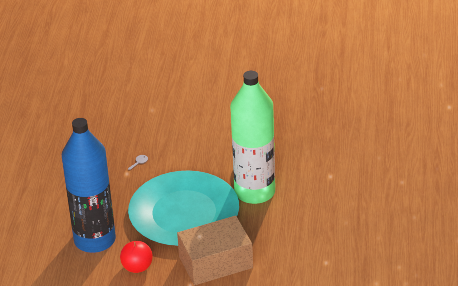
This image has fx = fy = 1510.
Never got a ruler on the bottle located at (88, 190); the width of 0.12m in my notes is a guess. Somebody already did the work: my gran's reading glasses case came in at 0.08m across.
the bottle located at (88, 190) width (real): 0.09m.
